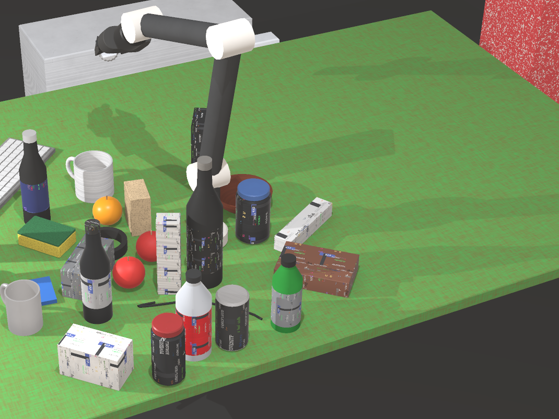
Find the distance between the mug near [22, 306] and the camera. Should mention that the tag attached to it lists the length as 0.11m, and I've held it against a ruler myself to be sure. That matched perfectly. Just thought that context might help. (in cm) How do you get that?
Actual span ≈ 11.0 cm, as given
Edge pixels: (17, 280), (29, 335)
Span in pixels = sqrt((29 - 17)^2 + (335 - 280)^2) = 56 px
Focal length ≈ 1220 px
Distance = focal length * actual span / span in pixels = 1220 * 11.0 / 56 = 239.6 cm
